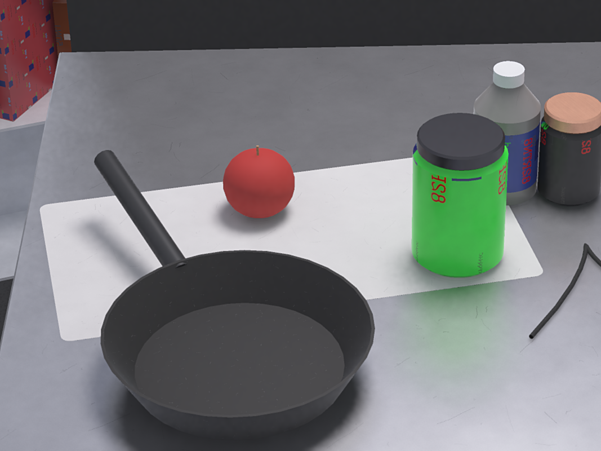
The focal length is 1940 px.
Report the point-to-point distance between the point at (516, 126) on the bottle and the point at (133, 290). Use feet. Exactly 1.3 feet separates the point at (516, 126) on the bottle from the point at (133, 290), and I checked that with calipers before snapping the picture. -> 1.3 feet.
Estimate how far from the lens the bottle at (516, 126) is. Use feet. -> Approx. 5.9 feet.
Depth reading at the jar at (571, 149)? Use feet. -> Approx. 5.9 feet.
